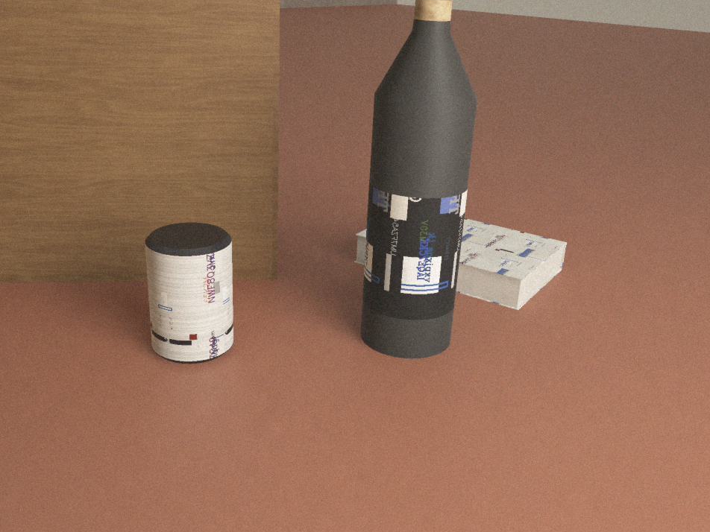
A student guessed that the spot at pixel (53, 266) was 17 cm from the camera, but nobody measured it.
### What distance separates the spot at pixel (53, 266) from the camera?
Seen from the camera, the spot at pixel (53, 266) lies at a depth of 79.4 cm.

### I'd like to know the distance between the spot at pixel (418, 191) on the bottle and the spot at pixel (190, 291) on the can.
Straight-line distance, the spot at pixel (418, 191) on the bottle to the spot at pixel (190, 291) on the can: 21 cm.

